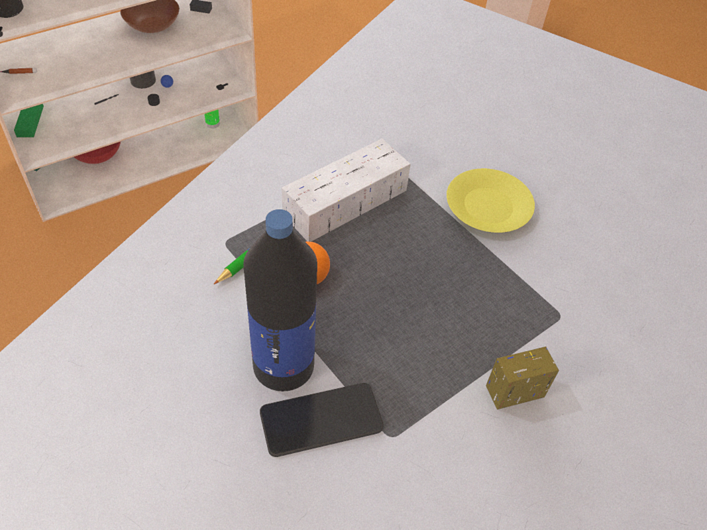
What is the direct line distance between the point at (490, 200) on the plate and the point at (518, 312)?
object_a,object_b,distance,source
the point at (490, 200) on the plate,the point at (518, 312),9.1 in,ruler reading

Using the given value, 9.1 in.

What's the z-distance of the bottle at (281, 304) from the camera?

It's 33.8 in away.

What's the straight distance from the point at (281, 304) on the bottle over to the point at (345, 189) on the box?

Straight line: 14.6 in.

